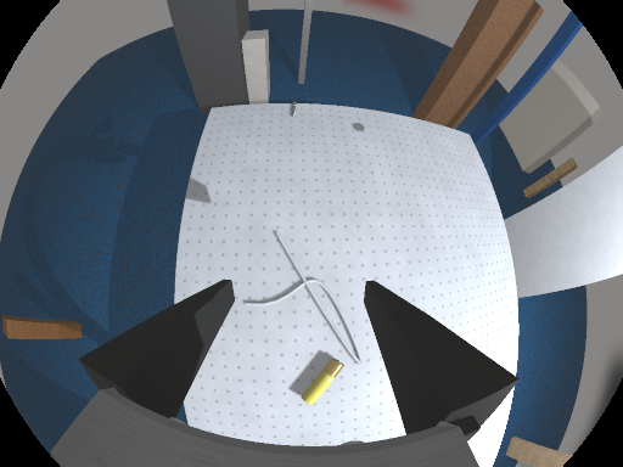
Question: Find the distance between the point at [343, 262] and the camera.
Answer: 0.273 meters.

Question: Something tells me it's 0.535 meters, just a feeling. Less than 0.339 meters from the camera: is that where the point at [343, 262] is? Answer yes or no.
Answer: Yes.

